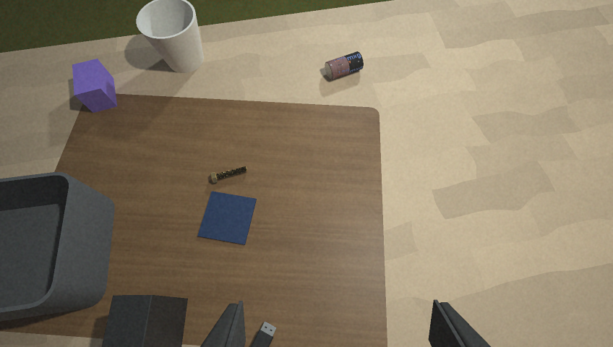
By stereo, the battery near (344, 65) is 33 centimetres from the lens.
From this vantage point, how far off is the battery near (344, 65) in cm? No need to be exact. 33 centimetres
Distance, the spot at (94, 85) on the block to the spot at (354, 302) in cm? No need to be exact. 31 centimetres
